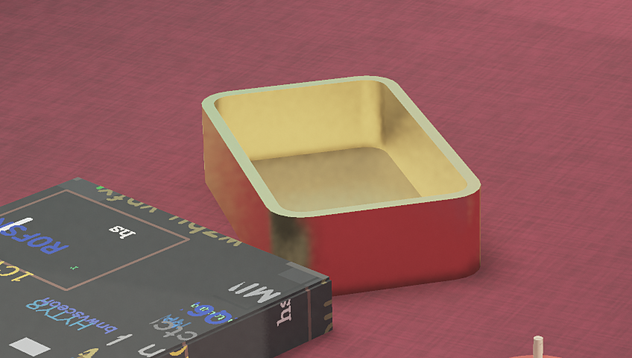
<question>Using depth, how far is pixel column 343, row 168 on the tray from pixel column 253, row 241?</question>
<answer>That's roughly 8.4 cm.</answer>
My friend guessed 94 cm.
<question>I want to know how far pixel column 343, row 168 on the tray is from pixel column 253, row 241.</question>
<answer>About 8.4 cm, straight-line.</answer>
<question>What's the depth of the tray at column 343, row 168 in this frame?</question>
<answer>The camera is 100.4 cm from the tray at column 343, row 168.</answer>
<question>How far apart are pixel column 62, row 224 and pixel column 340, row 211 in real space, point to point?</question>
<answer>roughly 9.8 cm</answer>
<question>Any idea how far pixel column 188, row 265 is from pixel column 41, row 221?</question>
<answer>Looks like 6.5 cm.</answer>
